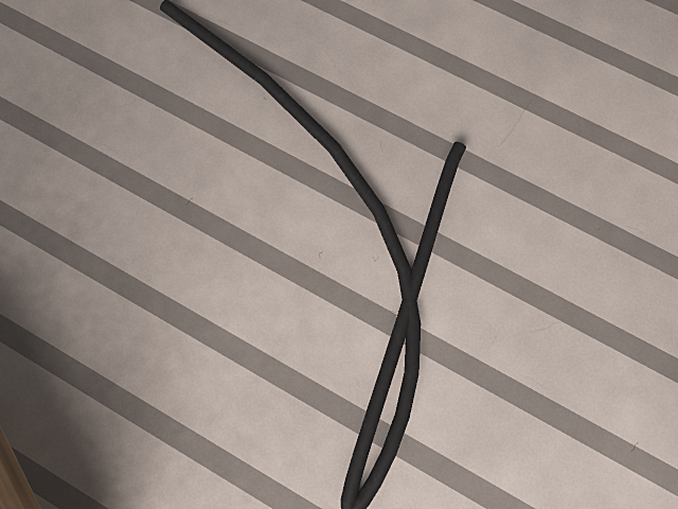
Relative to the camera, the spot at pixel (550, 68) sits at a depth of 11.9 inches.
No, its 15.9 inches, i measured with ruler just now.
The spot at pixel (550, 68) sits 15.9 inches from the camera.
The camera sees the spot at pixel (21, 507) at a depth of 12.1 inches.
